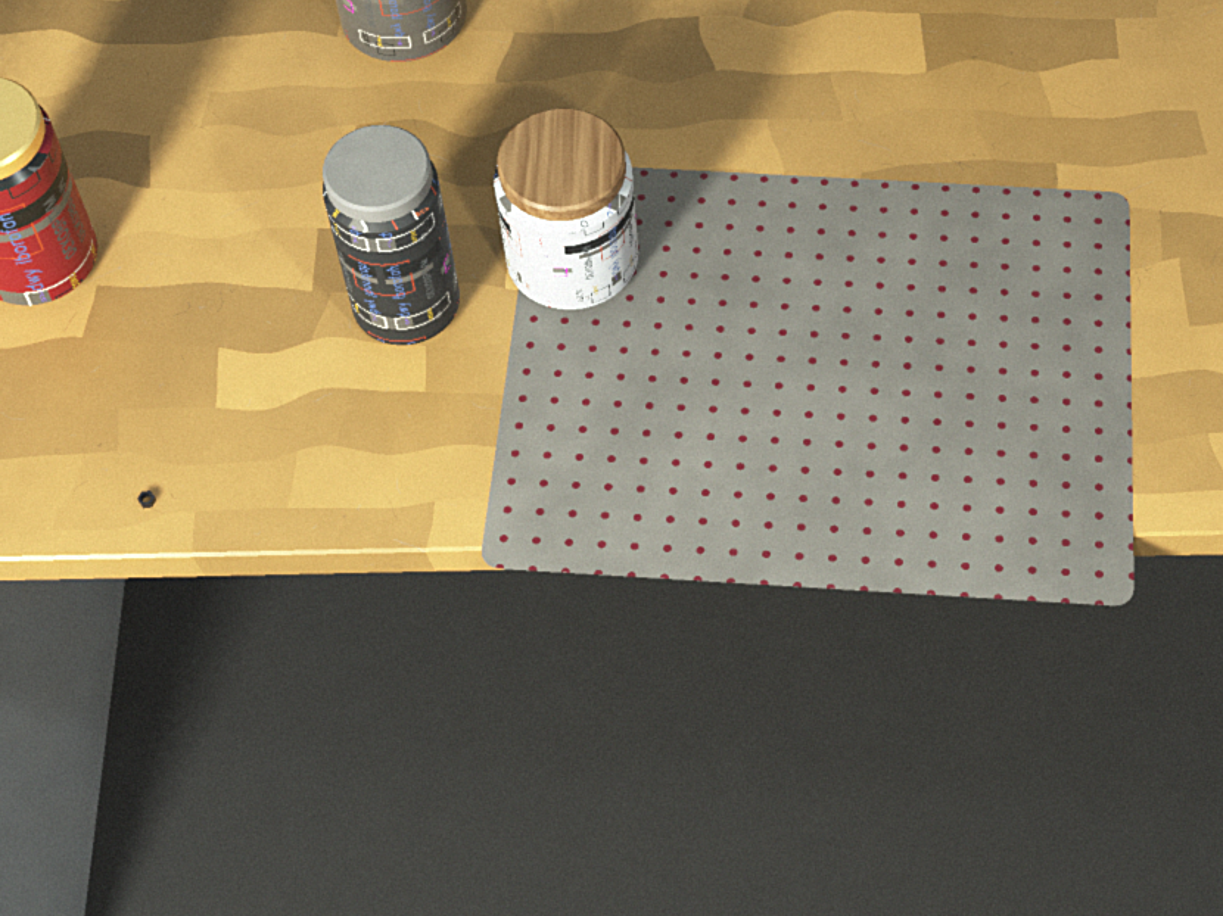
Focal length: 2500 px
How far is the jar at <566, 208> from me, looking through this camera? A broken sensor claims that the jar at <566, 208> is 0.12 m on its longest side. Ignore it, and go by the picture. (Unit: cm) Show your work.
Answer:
Actual size ≈ 13.1 cm
Edges: (556, 110), (576, 308)
Size in pixels = √((576 − 556)² + (308 − 110)²) = 199 px
Distance from the camera = focal length × actual size / size in pixels = 2500 × 13.1 / 199 = 164.6 cm
